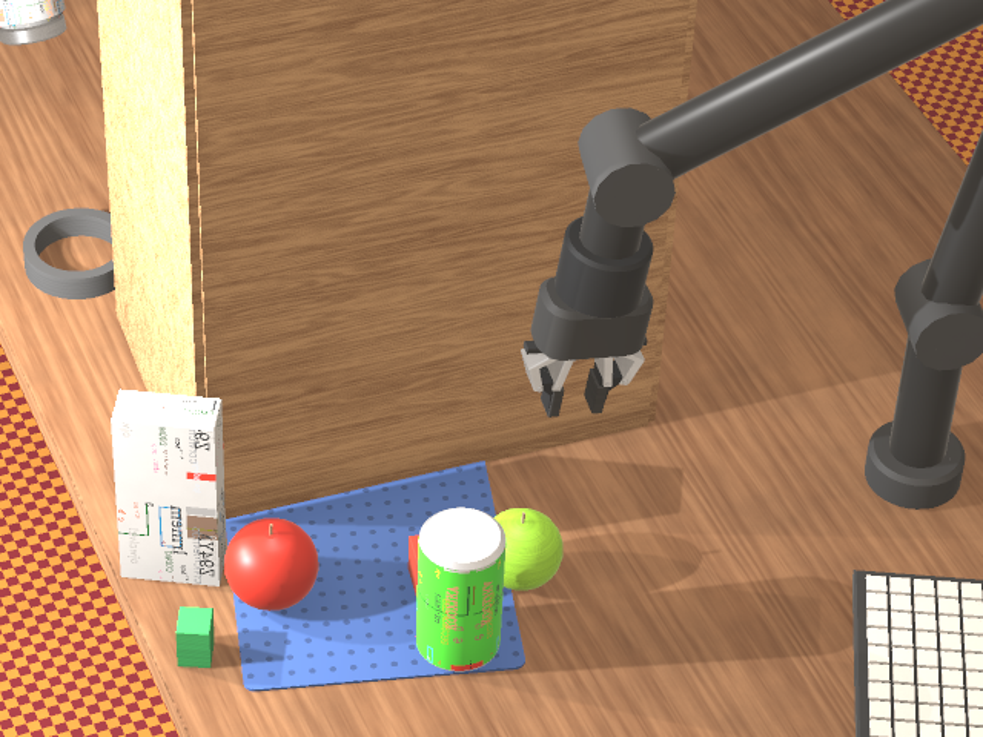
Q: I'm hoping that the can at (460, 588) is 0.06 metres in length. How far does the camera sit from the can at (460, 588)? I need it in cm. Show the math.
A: Actual span ≈ 13.1 cm
Opposite edges: (458, 670), (463, 509)
Apparent span = sqrt((463 - 458)^2 + (670 - 509)^2) = 161 px
Focal length ≈ 3070 px
Depth = focal length * actual span / apparent span = 3070 * 13.1 / 161 = 249.8 cm
